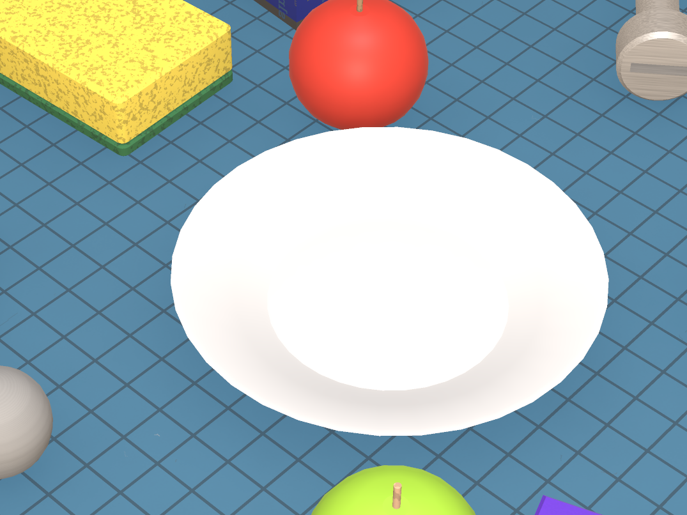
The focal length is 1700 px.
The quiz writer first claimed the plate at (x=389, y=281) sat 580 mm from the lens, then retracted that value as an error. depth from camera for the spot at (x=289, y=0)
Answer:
roughly 782 mm
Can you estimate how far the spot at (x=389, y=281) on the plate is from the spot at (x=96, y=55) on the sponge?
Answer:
roughly 165 mm
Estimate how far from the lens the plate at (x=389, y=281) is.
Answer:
roughly 669 mm
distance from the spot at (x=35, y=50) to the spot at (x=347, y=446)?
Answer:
roughly 235 mm
